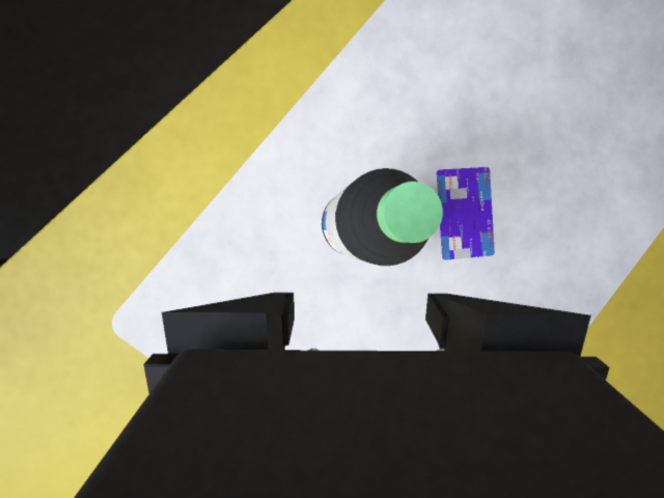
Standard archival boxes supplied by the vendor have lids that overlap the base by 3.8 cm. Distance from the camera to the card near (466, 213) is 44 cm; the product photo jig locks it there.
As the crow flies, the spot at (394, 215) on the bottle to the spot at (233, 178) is 24.4 cm.
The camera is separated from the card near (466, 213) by 44 cm.
